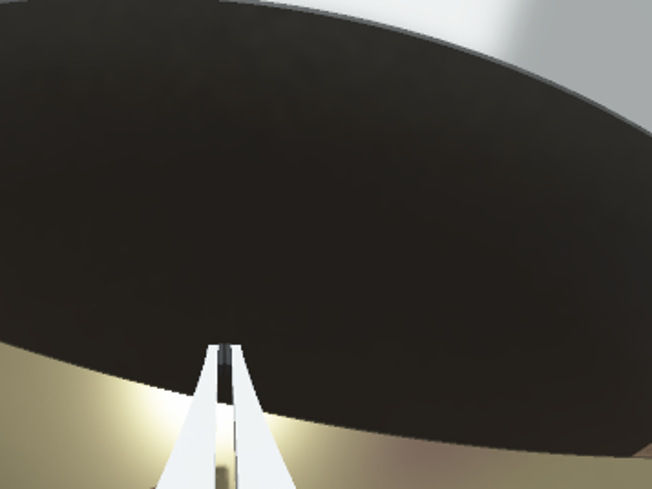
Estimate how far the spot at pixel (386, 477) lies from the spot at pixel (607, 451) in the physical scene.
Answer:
0.896 meters.
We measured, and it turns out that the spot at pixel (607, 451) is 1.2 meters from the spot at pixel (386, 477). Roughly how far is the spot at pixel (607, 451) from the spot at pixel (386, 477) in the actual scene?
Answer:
1.2 meters.
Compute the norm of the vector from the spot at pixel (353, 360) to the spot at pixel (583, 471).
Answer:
0.519 meters.
